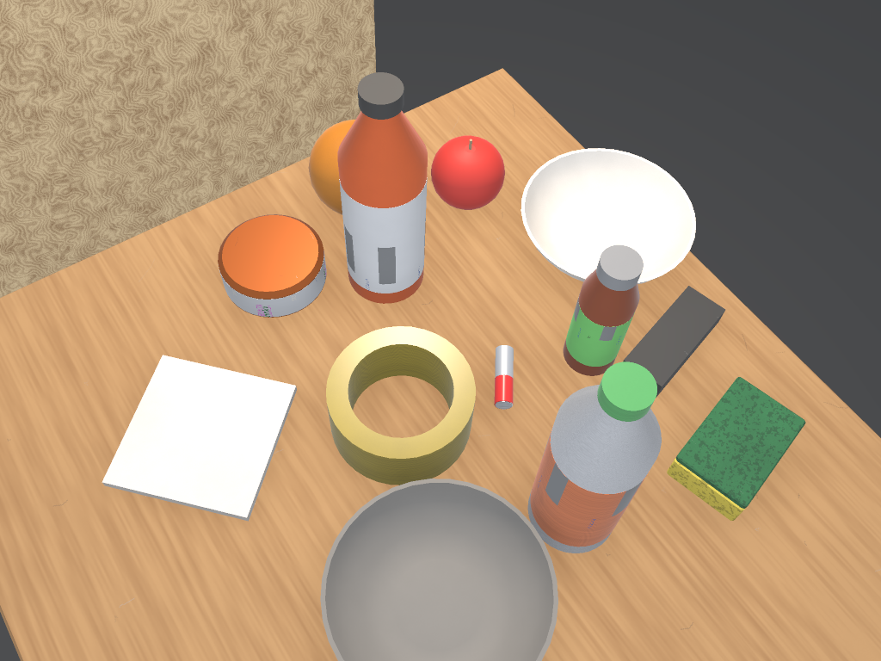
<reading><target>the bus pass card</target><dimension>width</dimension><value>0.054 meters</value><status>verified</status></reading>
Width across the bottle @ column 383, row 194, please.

I'd estimate 0.061 meters.

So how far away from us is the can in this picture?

The depth is 0.689 meters.

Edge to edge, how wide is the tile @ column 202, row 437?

0.11 meters or so.

